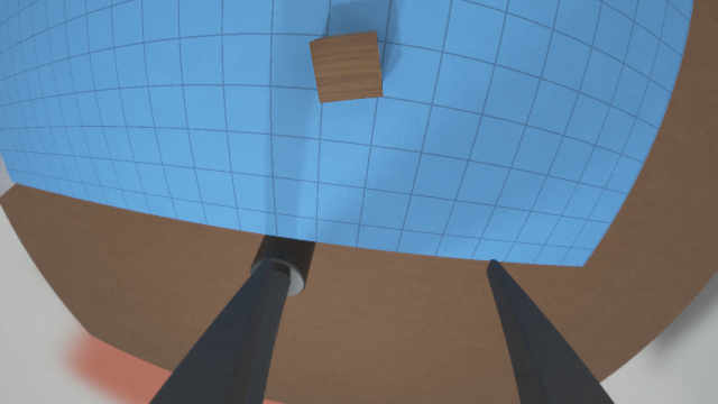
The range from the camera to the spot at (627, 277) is 67 inches.
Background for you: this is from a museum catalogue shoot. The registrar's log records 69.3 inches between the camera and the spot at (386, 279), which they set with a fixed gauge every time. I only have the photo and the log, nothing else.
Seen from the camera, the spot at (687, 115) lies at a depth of 36.8 inches.
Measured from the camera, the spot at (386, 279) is 69.3 inches away.
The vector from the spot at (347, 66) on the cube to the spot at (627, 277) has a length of 107.7 inches.
